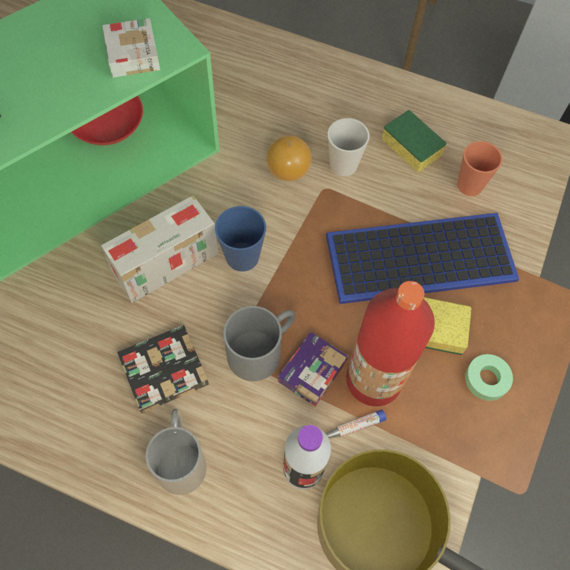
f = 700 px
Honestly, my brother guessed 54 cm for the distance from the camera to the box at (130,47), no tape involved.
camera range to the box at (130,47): 102.1 cm
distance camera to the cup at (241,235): 117.1 cm
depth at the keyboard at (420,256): 116.9 cm
